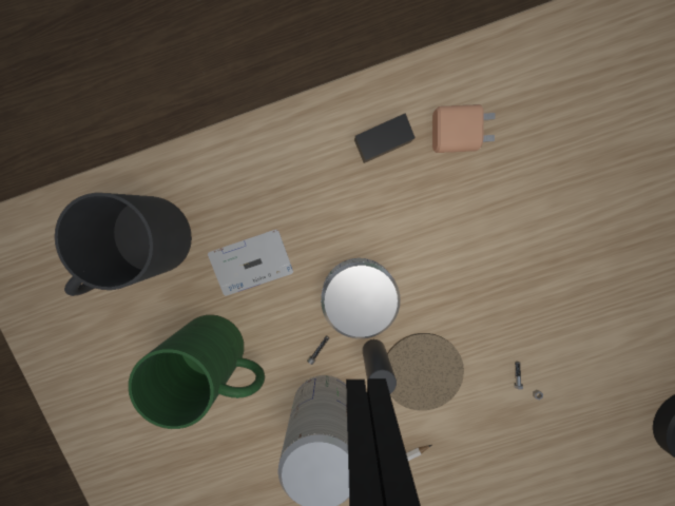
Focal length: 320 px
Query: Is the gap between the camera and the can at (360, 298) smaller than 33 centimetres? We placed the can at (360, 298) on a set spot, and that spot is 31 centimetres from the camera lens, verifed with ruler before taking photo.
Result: Yes
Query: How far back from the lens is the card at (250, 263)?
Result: Depth: 33.8 centimetres.
